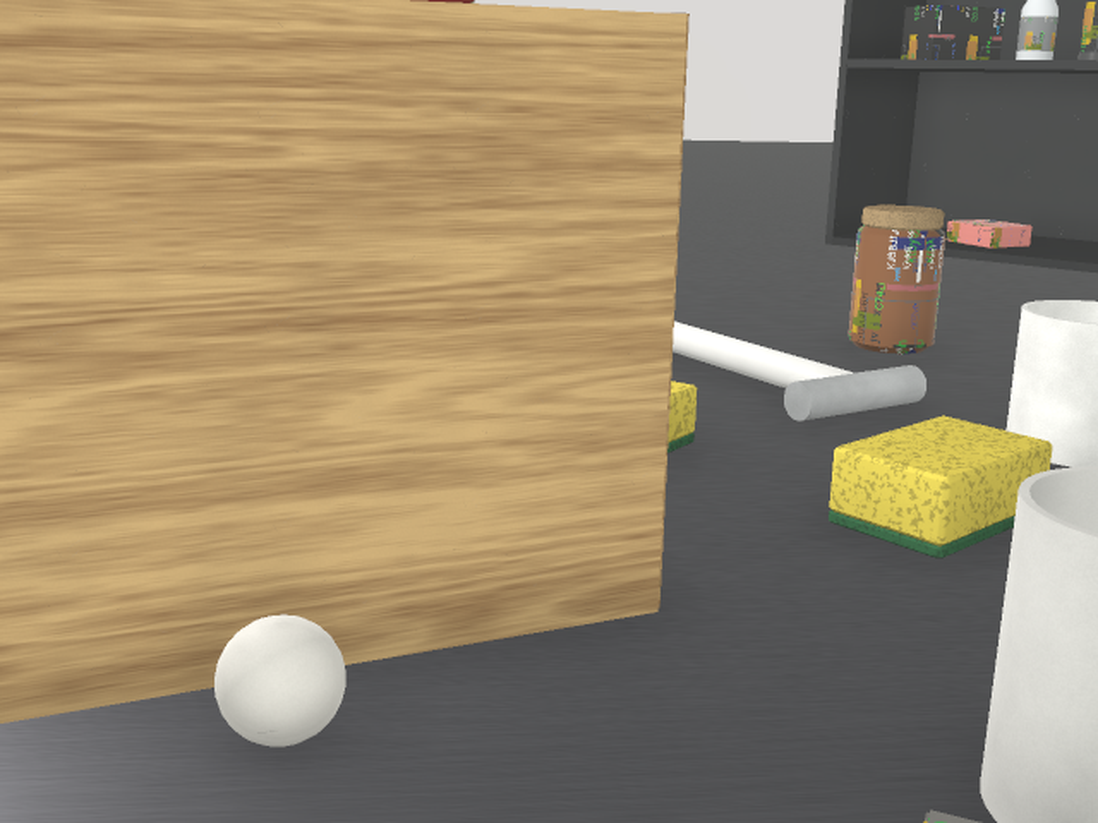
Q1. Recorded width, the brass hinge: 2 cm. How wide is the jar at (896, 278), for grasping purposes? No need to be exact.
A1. 7 cm

